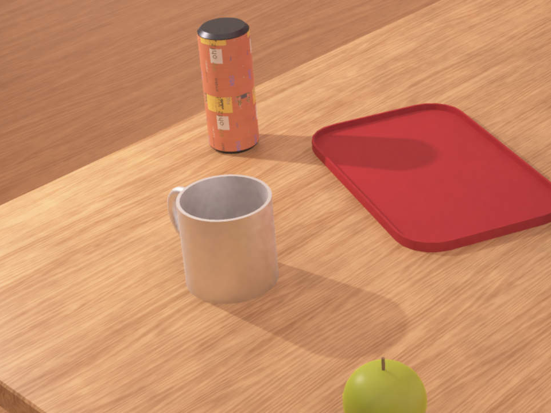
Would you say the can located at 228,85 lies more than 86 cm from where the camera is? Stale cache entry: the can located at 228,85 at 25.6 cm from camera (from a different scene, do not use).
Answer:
Yep.
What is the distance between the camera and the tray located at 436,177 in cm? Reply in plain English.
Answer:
126.6 cm.
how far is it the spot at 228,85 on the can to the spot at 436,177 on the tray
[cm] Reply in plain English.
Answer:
My estimate is 22.9 cm.
